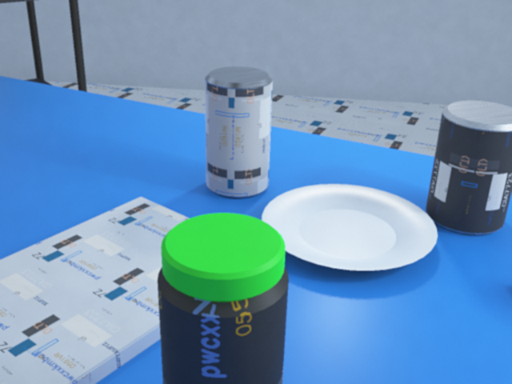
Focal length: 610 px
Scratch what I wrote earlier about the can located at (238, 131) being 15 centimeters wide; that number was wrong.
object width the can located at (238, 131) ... 6.3 centimeters
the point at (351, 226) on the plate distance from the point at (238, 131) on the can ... 14.1 centimeters
